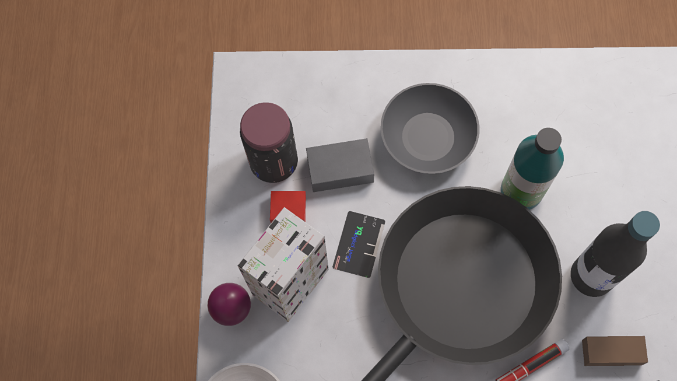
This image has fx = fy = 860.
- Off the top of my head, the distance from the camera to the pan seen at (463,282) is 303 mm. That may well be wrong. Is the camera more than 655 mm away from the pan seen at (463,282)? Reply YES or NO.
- YES
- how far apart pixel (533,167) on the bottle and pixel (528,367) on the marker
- 259 mm
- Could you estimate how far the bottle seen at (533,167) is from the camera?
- 1074 mm
